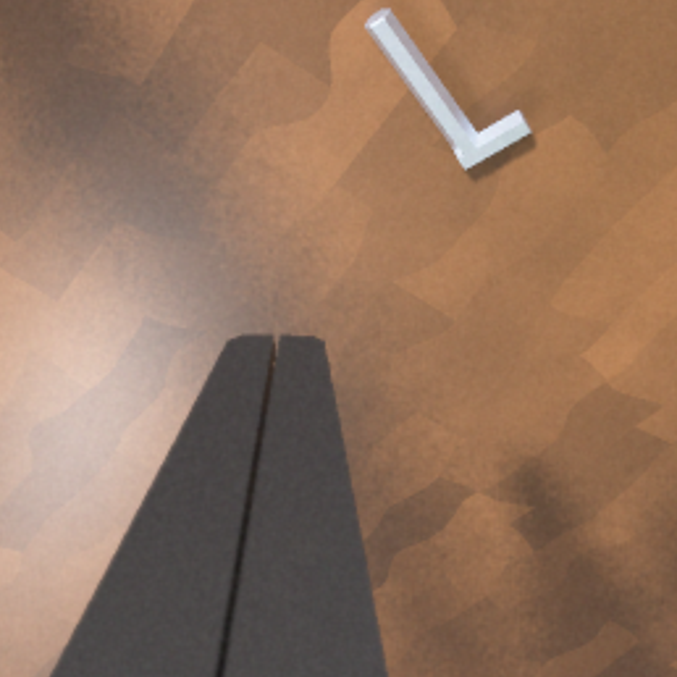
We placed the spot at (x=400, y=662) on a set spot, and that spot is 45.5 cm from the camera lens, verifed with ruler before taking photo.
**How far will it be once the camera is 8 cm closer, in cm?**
37.5 cm

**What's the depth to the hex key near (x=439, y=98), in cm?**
24.1 cm

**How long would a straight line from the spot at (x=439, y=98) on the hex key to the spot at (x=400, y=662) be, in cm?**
31.1 cm

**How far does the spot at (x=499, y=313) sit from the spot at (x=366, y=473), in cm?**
9.7 cm

